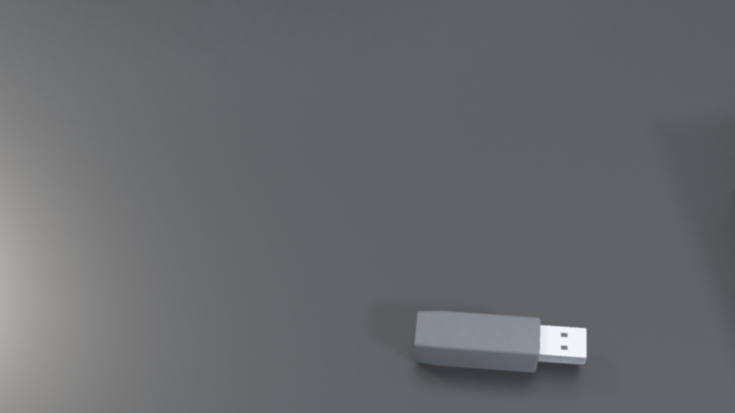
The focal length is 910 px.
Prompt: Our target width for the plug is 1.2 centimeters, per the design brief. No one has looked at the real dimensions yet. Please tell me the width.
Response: 1.4 centimeters

